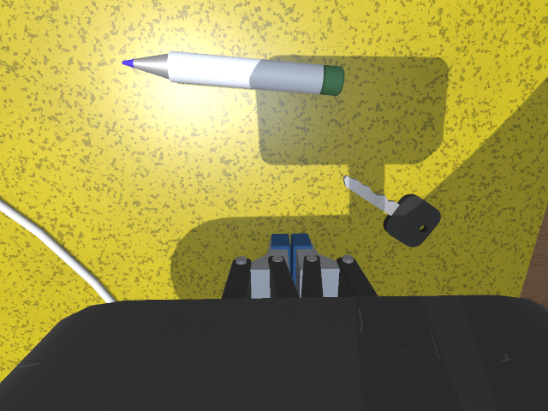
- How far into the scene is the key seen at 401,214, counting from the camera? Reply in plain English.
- About 15.5 centimeters.
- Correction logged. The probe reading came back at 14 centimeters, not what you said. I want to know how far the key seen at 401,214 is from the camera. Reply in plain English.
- Depth: 14 centimeters.
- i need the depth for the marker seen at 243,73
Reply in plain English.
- It's 11.1 centimeters away.
